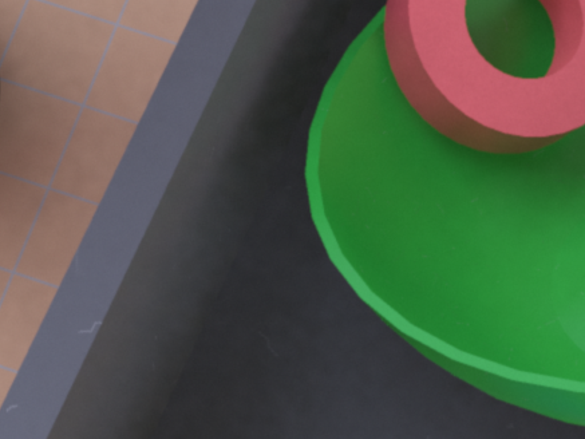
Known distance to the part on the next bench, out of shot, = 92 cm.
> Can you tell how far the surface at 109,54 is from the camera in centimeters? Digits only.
85.5
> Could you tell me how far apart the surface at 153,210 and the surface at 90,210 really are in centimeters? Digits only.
13.2
